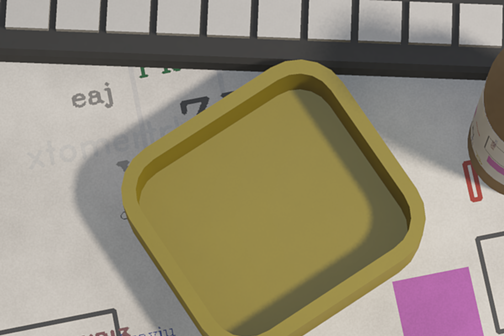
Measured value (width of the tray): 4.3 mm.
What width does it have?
It looks closer to 96 mm, so I'd double-check that 4.3 mm.
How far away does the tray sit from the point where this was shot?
834 mm
